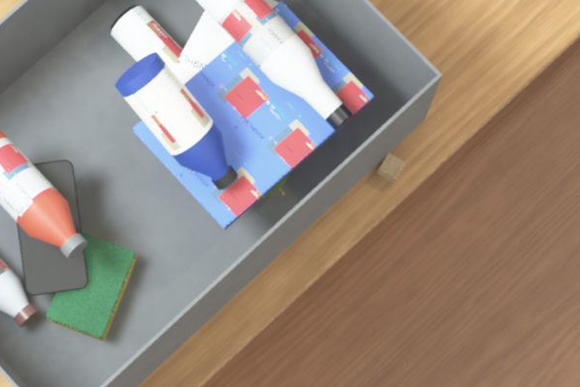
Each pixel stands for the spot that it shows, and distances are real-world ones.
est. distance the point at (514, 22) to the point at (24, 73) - 2.1 ft
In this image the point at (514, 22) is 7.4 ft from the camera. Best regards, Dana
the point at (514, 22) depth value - 7.4 ft
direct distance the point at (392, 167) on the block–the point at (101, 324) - 1.4 ft
